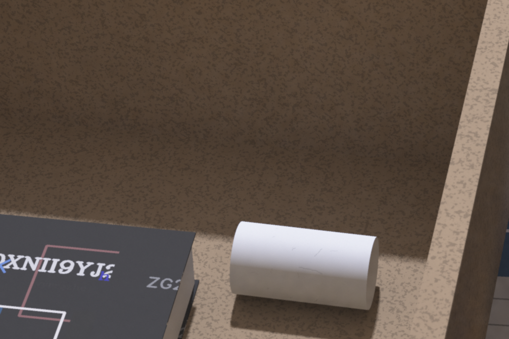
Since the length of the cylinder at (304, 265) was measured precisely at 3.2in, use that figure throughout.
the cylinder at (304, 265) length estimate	3.2in
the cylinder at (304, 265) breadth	1.6in
